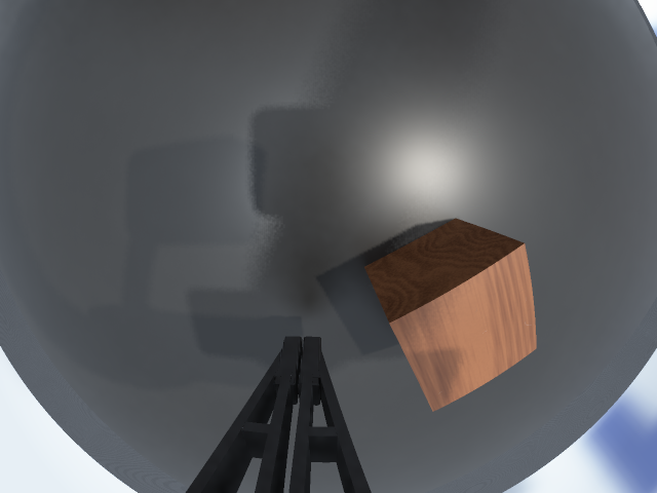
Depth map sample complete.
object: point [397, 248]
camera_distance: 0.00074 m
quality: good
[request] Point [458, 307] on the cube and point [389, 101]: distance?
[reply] 0.081 m
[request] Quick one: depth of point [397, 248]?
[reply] That 0.00074 m doesn't fit this picture. I'd estimate 0.108 m.
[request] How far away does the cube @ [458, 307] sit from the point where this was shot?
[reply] 0.065 m
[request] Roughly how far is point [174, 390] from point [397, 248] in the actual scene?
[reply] 0.158 m
